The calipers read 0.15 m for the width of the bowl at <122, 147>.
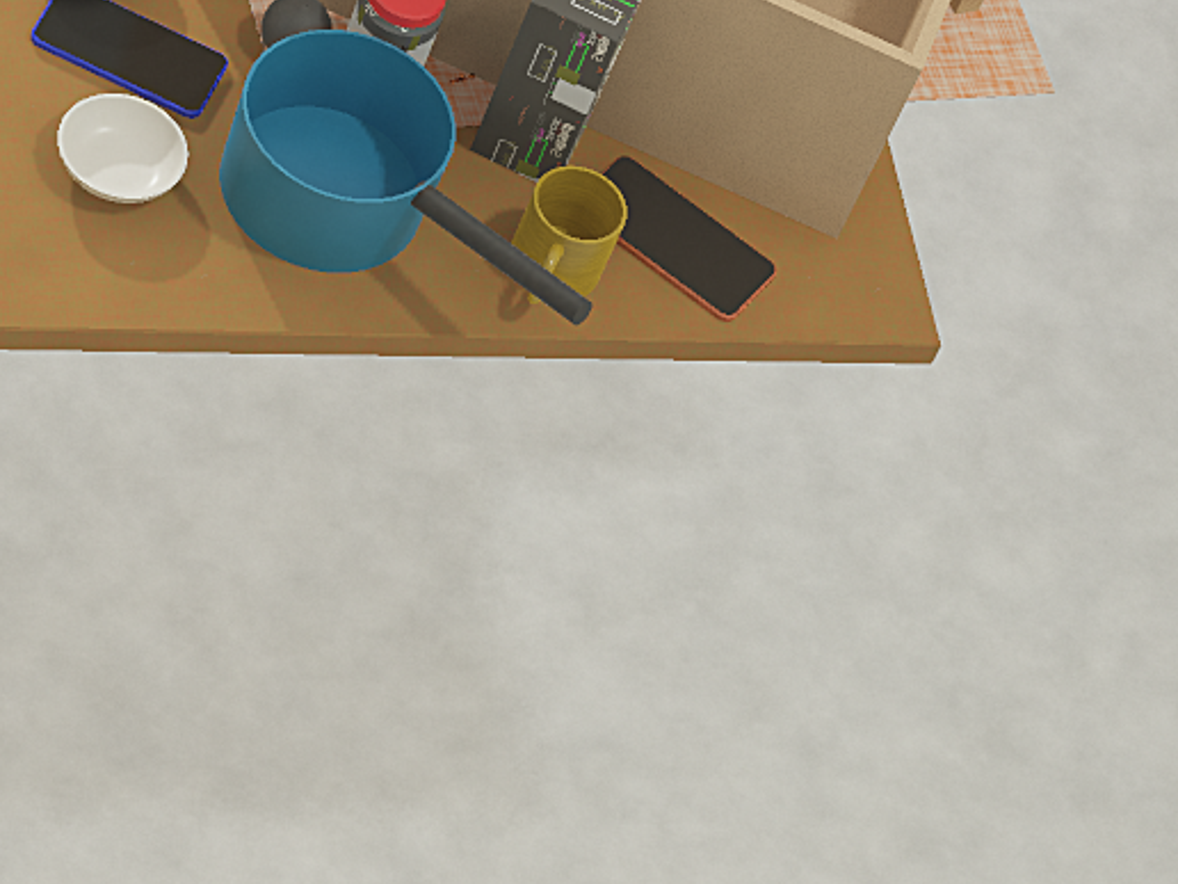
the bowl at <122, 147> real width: 0.15 m
